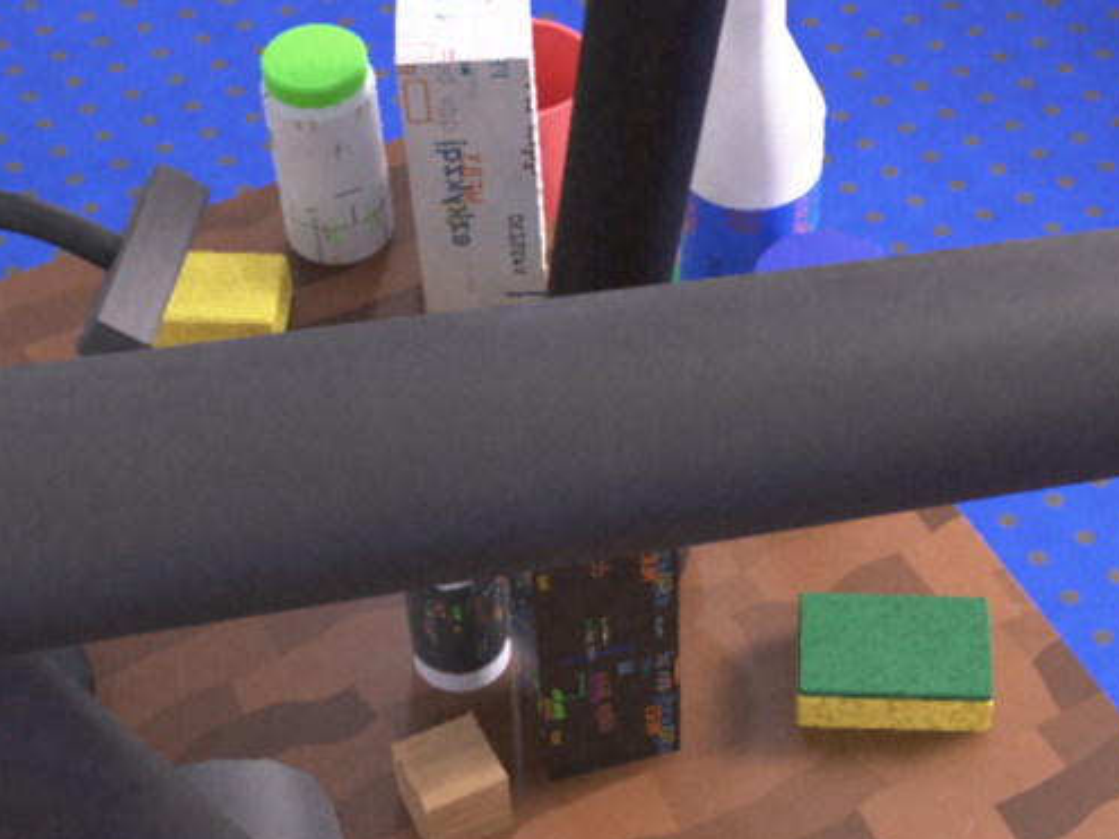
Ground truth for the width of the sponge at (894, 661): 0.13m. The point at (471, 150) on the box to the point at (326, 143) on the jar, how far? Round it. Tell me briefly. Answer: It comes to 0.13m.
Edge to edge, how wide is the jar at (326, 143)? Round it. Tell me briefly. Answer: 0.08m wide.
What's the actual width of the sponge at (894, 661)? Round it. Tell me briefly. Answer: You said it's 0.13m.
